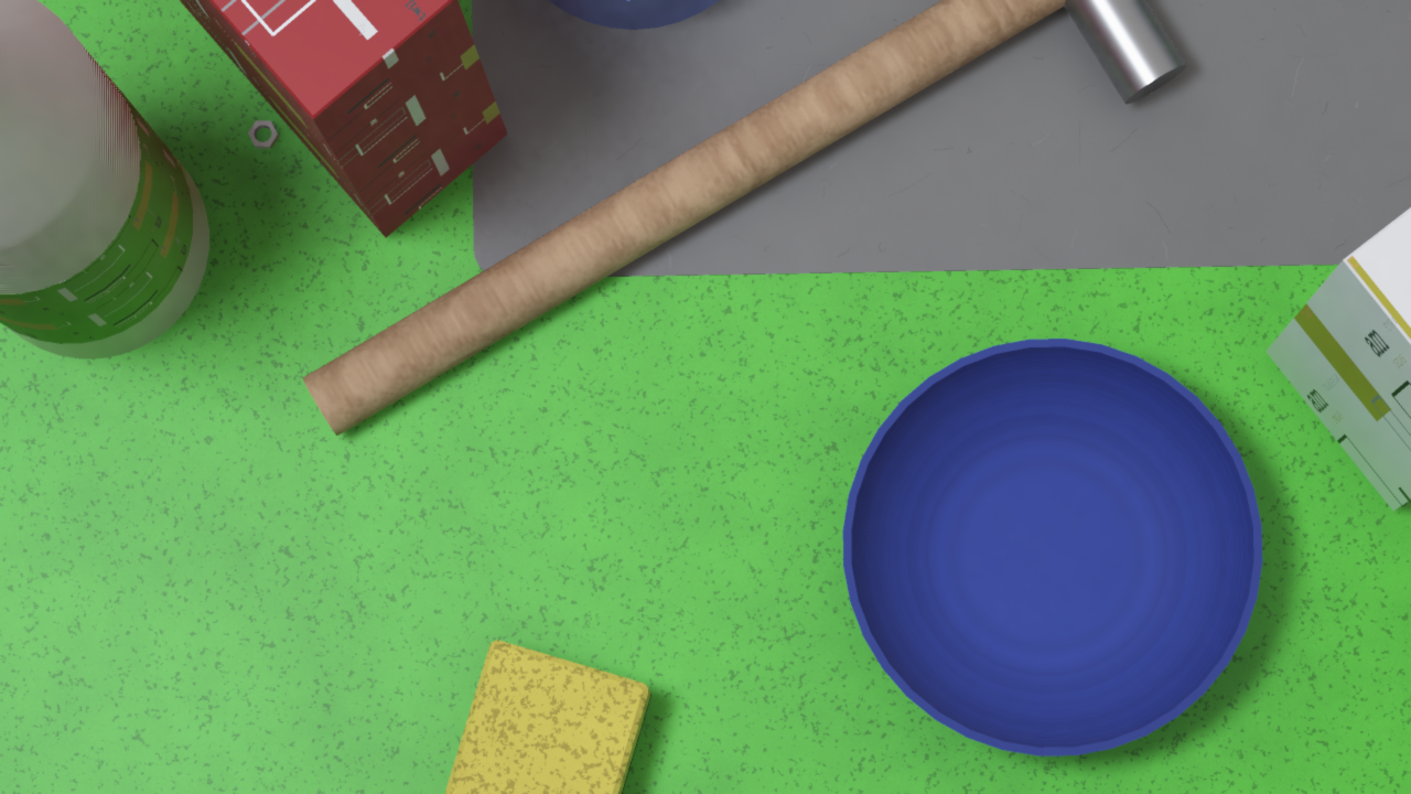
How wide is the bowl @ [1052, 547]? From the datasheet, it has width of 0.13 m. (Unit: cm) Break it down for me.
True span = 13.0 cm (as stated)
No estimate is needed, so the answer is 13.0 cm.
